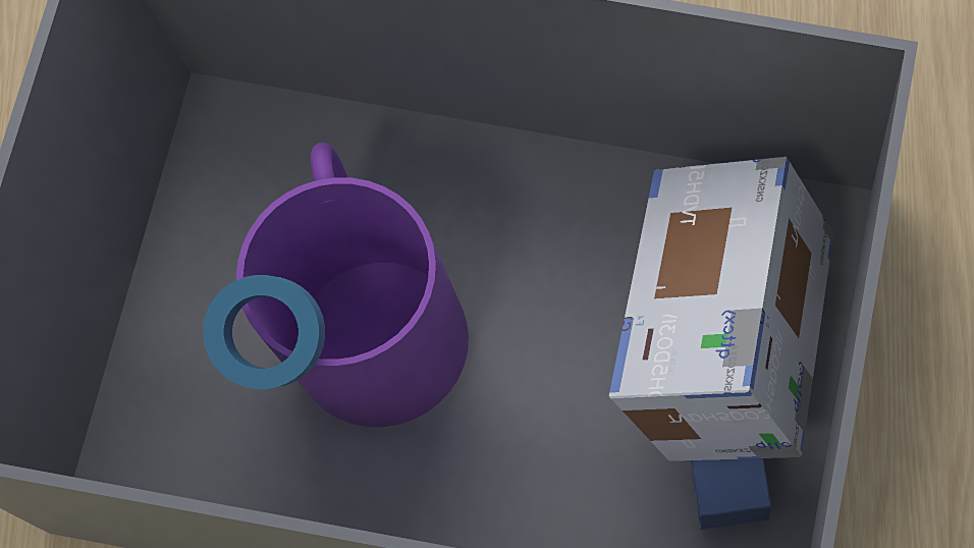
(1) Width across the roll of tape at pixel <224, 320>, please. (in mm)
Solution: 52
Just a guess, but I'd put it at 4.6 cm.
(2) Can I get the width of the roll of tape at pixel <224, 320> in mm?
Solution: 52
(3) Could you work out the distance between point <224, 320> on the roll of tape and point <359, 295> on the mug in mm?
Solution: 150
